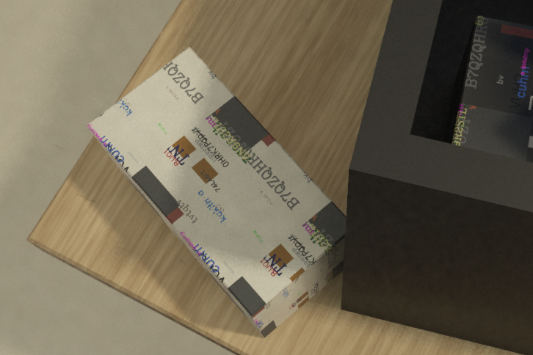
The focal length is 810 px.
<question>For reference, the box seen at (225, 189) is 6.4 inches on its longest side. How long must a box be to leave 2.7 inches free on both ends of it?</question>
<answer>11.8 inches.</answer>
